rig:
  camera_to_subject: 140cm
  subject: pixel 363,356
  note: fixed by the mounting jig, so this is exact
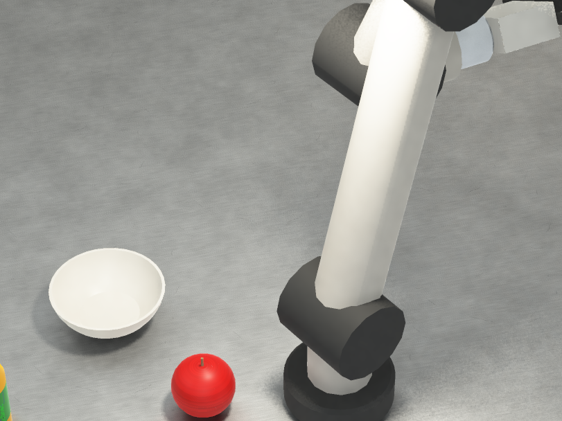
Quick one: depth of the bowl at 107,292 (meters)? 1.56
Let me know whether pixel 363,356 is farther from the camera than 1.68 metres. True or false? False
